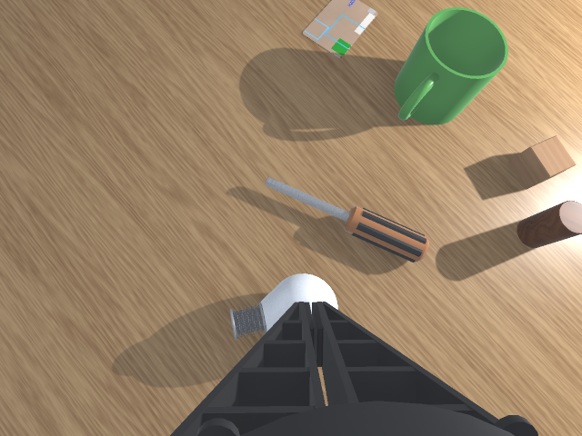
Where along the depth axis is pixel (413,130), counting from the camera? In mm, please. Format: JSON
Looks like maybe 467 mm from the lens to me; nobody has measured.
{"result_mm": 421}

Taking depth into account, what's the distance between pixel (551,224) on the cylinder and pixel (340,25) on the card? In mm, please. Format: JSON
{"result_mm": 309}

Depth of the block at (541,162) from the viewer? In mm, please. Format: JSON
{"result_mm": 384}

